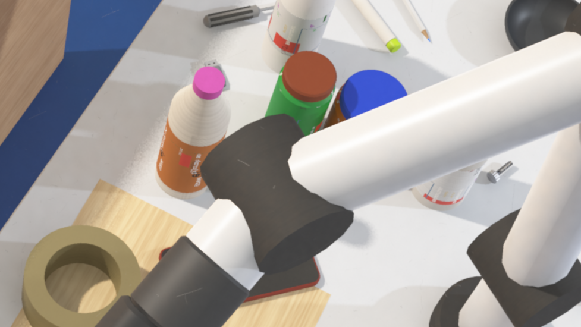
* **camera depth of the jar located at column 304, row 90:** 1.8 m
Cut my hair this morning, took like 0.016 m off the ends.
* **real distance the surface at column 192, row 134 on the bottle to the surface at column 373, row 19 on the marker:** 0.3 m
